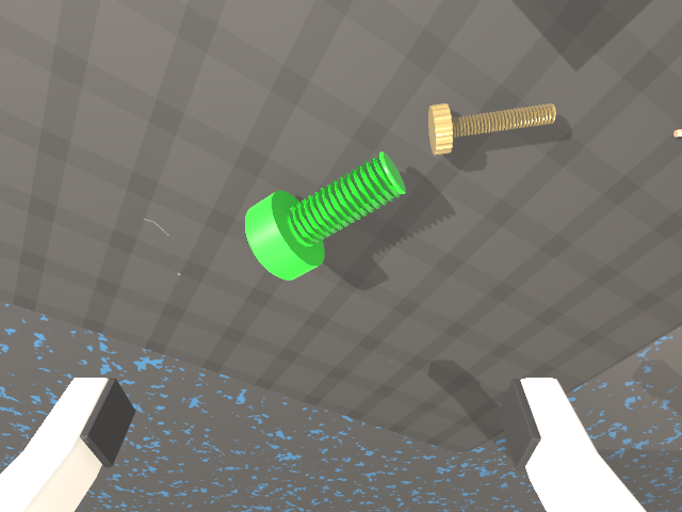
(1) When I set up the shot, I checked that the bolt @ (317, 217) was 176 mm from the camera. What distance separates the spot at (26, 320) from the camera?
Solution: 260 mm
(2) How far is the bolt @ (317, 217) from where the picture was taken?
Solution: 176 mm
